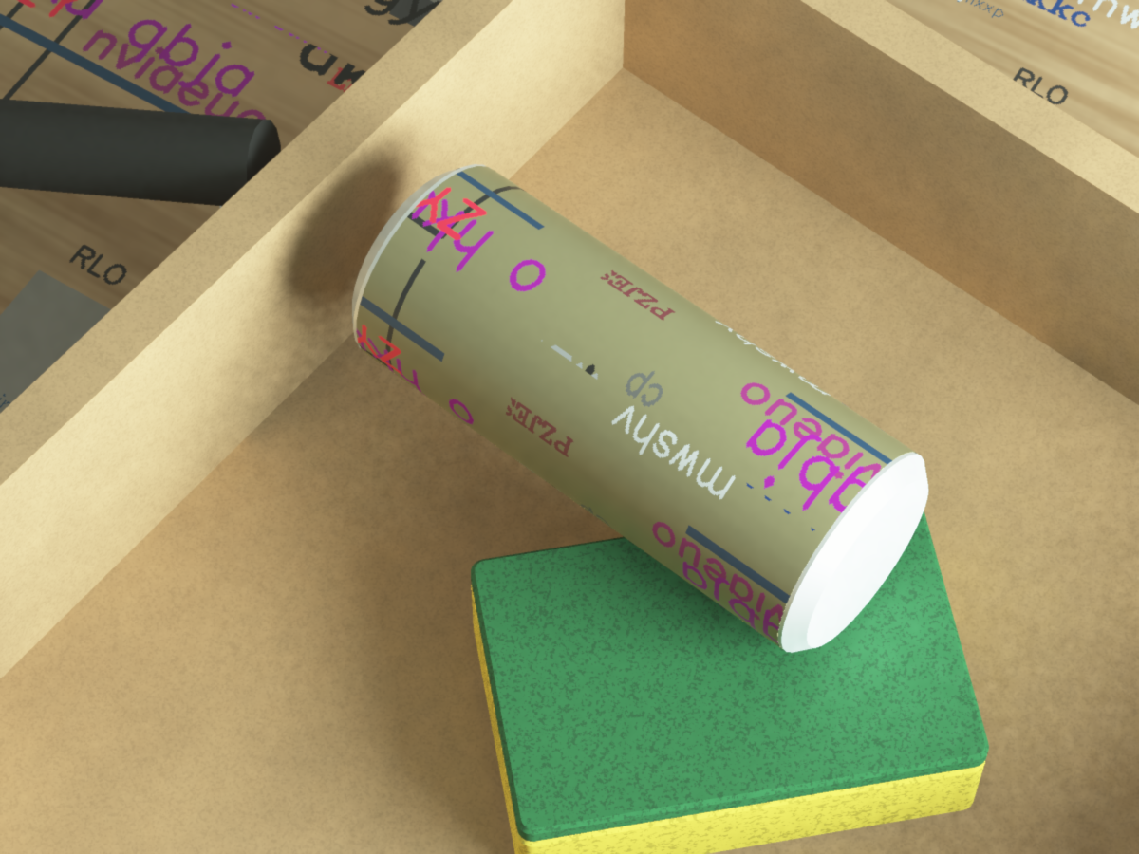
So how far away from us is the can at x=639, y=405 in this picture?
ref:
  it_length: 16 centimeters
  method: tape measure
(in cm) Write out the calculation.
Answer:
Real size: about 16.0 cm (as stated)
Edge pixels: (378, 235), (886, 575)
Size in the image = sqrt((886 - 378)^2 + (575 - 235)^2) = 611 px
Focal length: about 2970 px
Depth = focal length * real size / size in the image = 2970 * 16.0 / 611 = 77.8 cm
